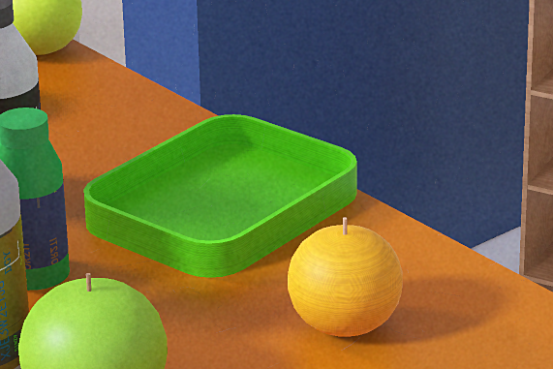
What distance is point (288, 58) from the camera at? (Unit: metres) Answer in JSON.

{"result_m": 2.72}

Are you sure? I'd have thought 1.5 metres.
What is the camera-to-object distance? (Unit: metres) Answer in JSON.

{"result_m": 2.72}

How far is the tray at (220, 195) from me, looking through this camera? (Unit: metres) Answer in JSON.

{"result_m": 1.39}

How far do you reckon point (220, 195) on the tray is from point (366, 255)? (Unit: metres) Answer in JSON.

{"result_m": 0.21}

